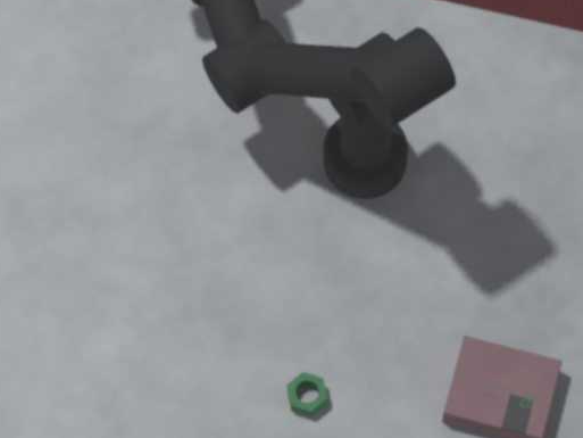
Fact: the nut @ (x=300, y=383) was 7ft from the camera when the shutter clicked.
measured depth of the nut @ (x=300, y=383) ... 7ft.
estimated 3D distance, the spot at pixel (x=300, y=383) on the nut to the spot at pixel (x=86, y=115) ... 1.1ft.
